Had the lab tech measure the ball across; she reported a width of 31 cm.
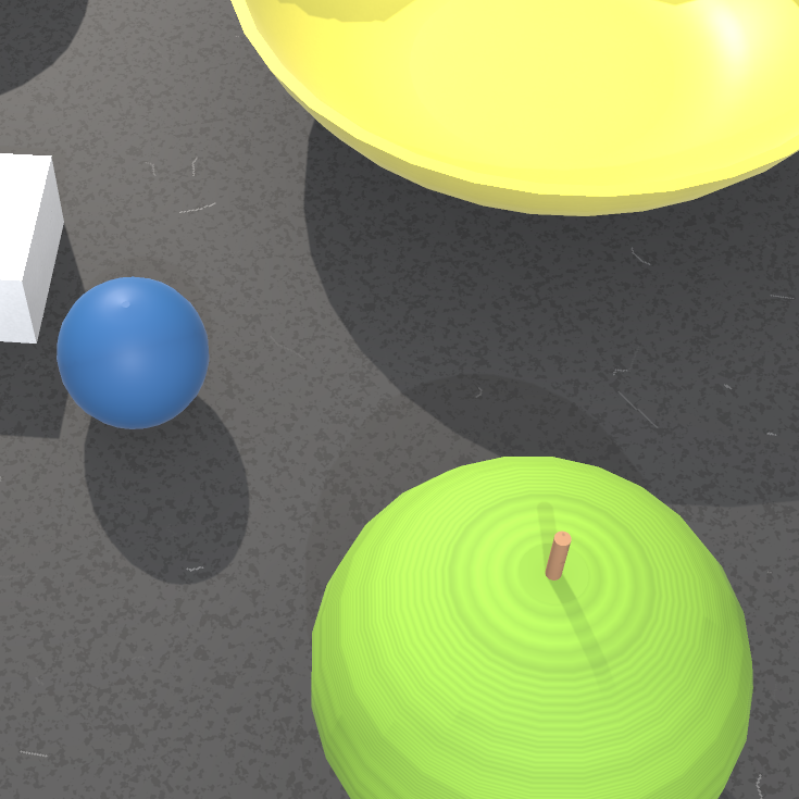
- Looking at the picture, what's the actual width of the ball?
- I think there's been a mix-up: it looks like 31 mm, not 31 cm.
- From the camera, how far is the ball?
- 305 mm
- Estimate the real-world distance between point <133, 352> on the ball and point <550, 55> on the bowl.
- 150 mm
